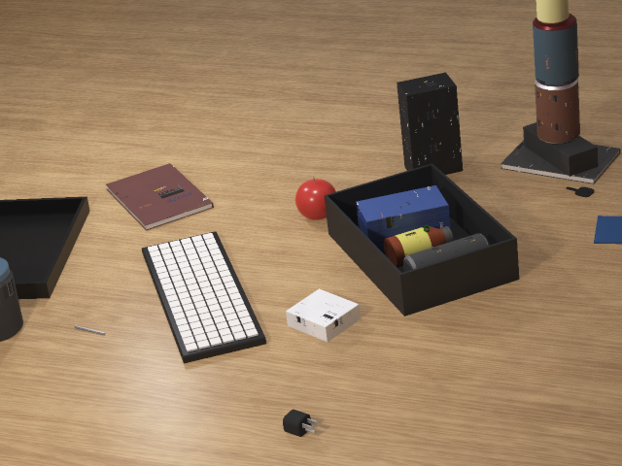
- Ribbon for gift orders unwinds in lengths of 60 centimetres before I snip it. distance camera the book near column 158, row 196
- 314 centimetres
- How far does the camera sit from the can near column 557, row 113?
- 302 centimetres
